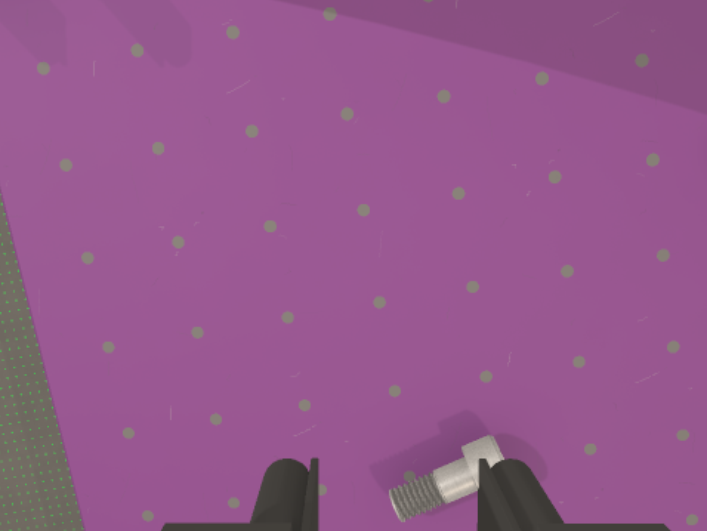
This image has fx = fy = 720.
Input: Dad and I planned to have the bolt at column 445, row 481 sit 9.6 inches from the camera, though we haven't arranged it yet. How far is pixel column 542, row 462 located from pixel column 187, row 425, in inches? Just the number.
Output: 6.6
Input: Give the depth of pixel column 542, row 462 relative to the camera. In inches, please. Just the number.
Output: 13.3
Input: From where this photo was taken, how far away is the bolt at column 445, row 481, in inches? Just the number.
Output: 12.6
